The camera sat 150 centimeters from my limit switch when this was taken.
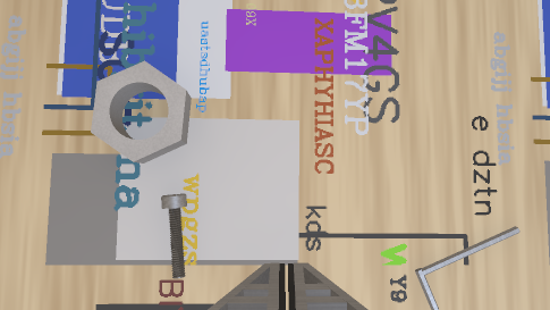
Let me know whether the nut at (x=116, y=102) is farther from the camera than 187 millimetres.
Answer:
no
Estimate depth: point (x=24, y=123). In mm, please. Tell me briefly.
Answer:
Point (x=24, y=123) has a depth from the camera of 168 millimetres.
